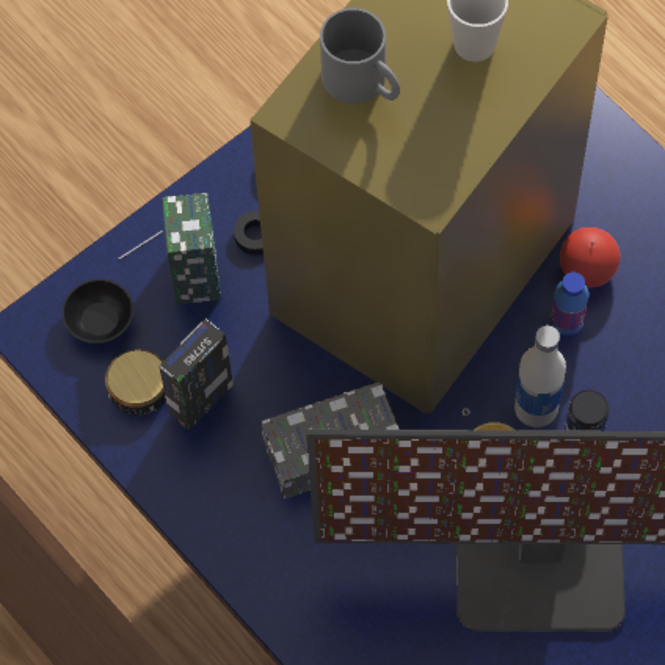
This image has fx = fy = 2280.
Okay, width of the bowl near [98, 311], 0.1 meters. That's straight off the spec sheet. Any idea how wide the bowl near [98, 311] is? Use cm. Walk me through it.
Real size = 10.0 cm (given)
No estimate is needed, so the answer is 10.0 cm.
